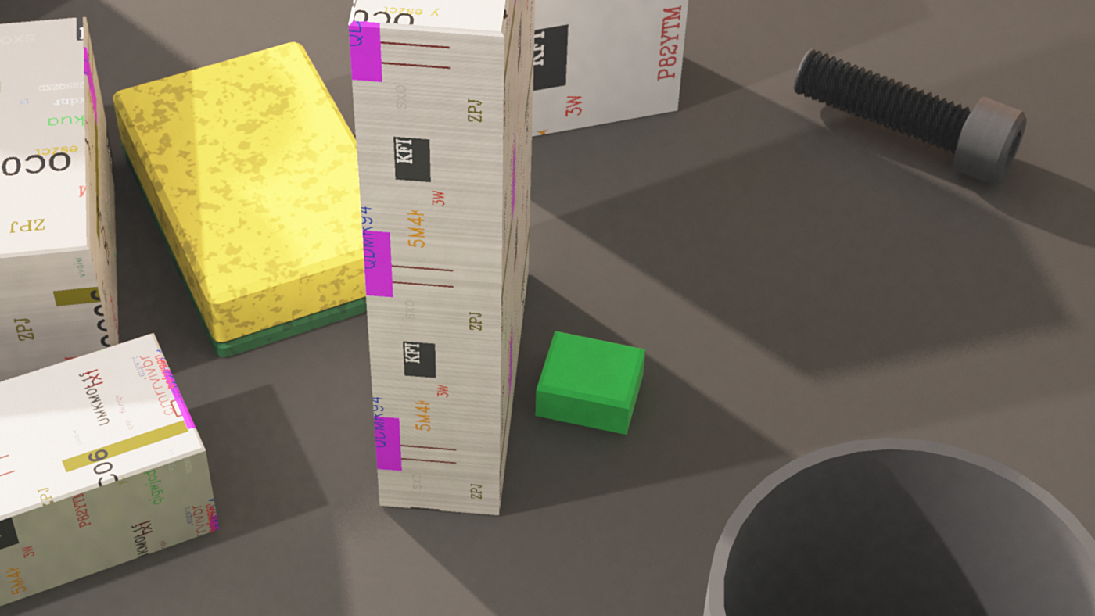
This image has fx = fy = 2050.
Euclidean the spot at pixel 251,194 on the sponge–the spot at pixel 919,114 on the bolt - 210 millimetres
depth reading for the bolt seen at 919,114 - 645 millimetres
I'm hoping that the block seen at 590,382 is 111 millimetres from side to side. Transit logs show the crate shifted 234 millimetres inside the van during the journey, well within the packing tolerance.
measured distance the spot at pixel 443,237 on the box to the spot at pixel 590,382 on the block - 110 millimetres
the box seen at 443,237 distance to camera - 478 millimetres
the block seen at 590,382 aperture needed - 27 millimetres
